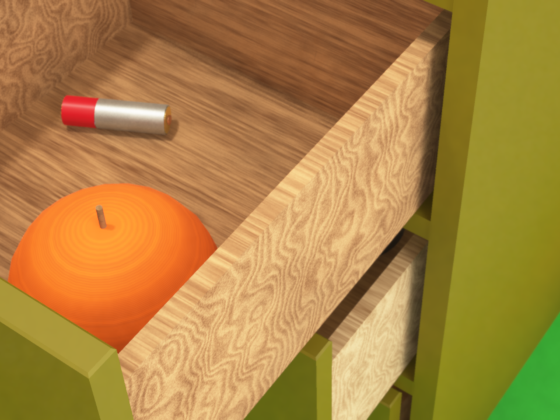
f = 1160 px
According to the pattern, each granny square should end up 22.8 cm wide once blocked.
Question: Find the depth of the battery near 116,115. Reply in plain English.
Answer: 54.1 cm or so.

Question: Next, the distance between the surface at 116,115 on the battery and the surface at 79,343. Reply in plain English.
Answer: approx 22.3 cm

